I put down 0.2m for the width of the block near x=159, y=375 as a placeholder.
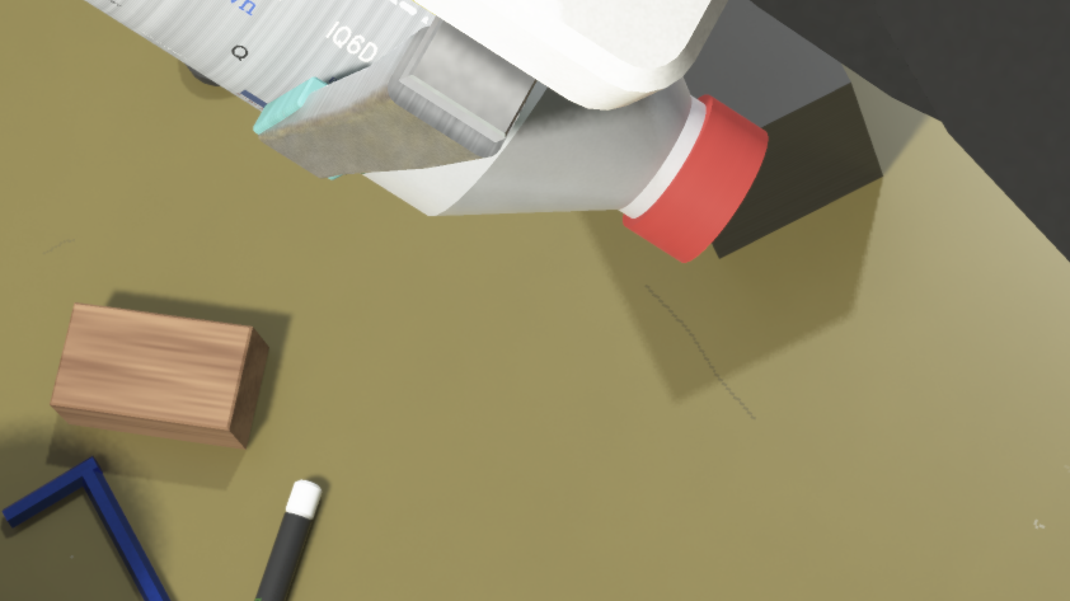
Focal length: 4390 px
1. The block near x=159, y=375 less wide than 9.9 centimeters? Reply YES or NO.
YES
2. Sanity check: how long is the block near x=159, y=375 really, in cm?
5.2 centimeters
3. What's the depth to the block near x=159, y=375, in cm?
112.8 centimeters
